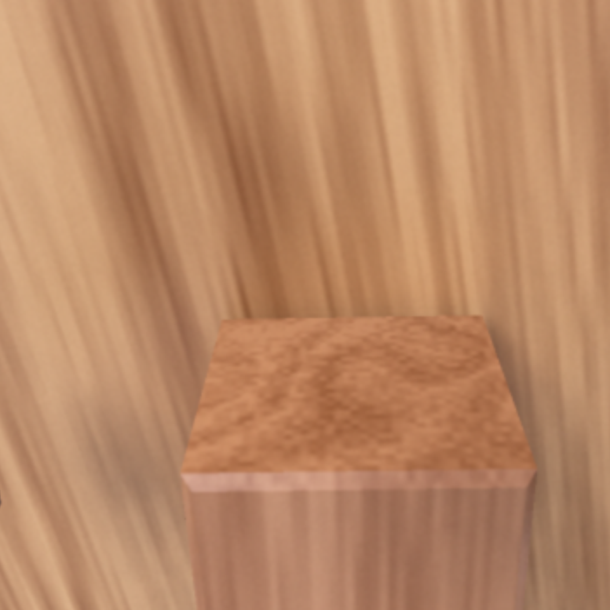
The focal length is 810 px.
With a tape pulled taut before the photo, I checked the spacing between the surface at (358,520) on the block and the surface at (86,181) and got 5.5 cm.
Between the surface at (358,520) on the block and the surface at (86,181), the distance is 5.5 cm.
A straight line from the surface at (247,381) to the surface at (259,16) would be 4.3 cm long.
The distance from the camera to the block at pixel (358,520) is 8.3 cm.
